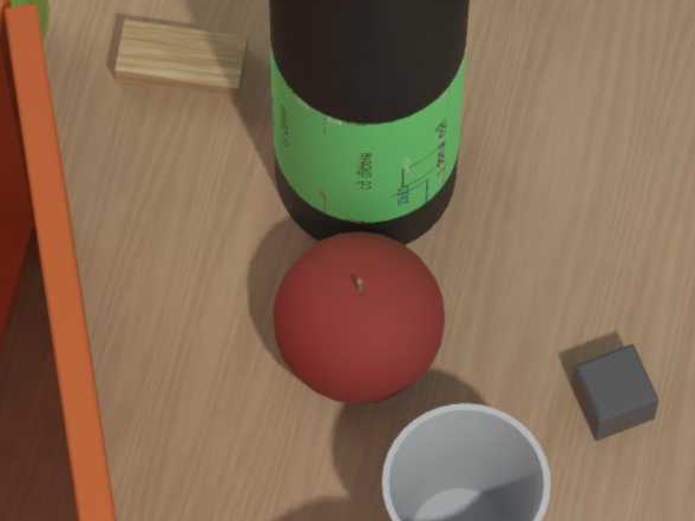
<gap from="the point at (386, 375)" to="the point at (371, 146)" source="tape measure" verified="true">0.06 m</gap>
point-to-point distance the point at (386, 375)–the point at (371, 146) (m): 0.06
